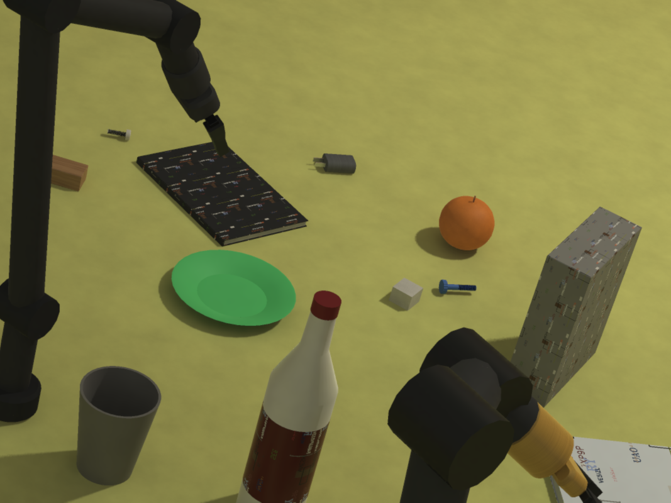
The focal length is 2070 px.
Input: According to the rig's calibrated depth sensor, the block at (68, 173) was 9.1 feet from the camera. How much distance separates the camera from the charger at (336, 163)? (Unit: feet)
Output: 9.7
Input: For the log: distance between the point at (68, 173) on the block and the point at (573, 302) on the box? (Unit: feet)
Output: 2.3
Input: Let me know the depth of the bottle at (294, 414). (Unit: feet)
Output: 7.3
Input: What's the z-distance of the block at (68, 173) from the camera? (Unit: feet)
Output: 9.1
